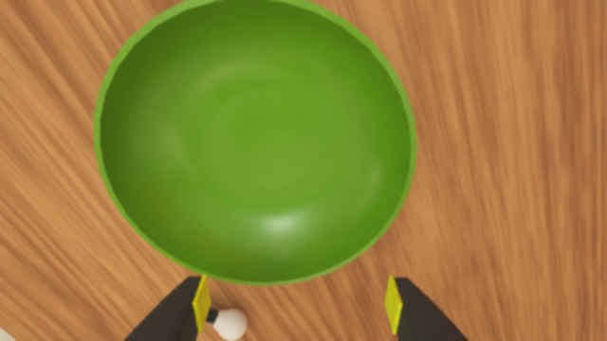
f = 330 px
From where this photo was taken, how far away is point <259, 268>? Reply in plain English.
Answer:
Maybe 20.6cm.
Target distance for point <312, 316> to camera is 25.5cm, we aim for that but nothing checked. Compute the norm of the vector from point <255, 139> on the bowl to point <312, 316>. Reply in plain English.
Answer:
Close to 16.2cm.
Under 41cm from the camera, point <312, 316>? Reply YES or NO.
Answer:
YES
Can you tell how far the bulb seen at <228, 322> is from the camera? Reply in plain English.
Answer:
Roughly 24.7cm.
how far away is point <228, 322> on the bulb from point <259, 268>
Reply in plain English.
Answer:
It comes to 7.3cm.
